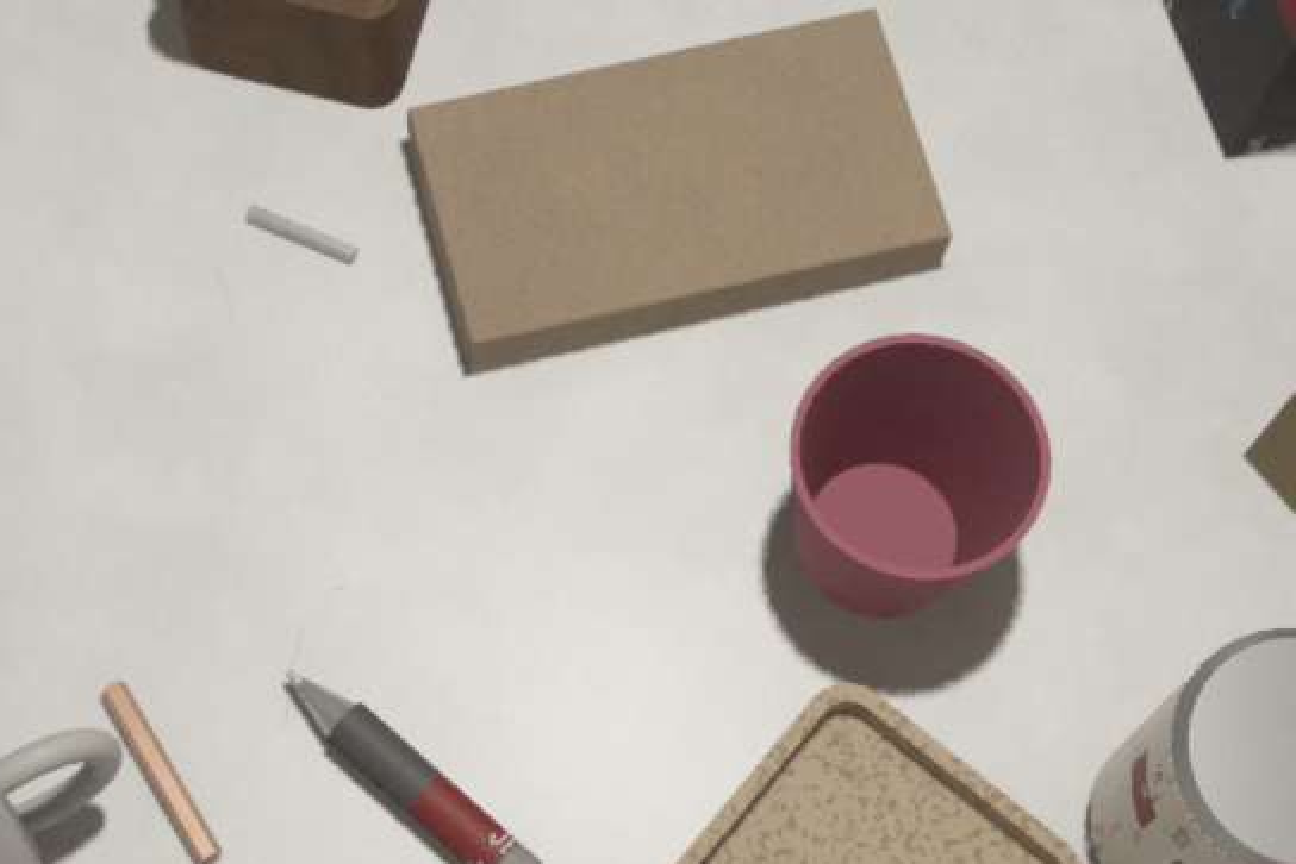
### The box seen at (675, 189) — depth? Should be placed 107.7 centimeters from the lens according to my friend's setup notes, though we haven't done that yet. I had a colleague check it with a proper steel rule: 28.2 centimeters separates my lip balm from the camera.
The camera sees the box seen at (675, 189) at a depth of 86 centimeters.

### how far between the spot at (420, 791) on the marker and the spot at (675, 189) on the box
The distance from the spot at (420, 791) on the marker to the spot at (675, 189) on the box is 21.9 centimeters.

